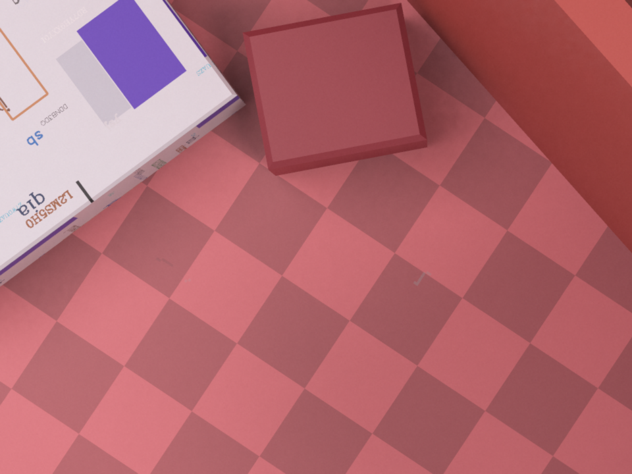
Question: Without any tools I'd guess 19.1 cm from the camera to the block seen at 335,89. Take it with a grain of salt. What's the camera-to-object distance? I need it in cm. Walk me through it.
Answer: Physical span ≈ 3.6 cm
Endpoints: (256, 104), (414, 74)
Span in pixels = √((414 - 256)² + (104 - 74)²) = 161 px
Focal length ≈ 2490 px
Depth = focal length · physical span / span in pixels = 2490 · 3.6 / 161 = 55.7 cm
